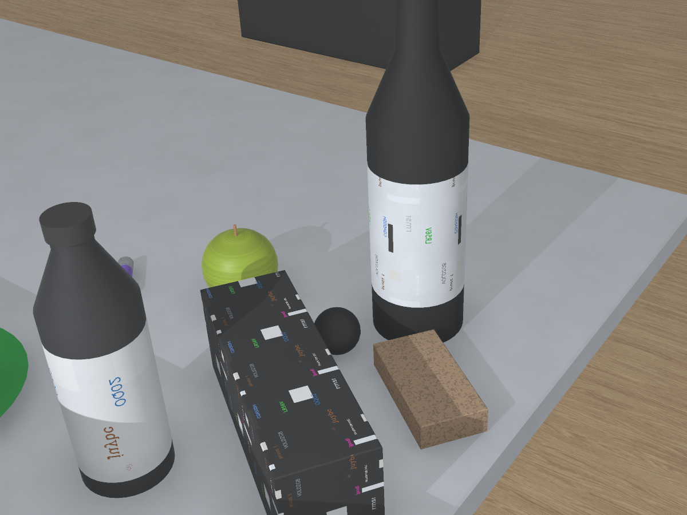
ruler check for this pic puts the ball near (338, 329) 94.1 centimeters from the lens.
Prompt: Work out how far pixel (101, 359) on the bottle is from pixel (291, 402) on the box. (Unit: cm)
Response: 16.2 cm.

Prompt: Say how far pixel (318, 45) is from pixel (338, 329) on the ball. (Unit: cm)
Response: 360 cm.

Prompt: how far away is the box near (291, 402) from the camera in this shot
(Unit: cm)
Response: 76.1 cm.

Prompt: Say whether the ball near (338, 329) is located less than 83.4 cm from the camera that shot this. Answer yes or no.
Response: No.

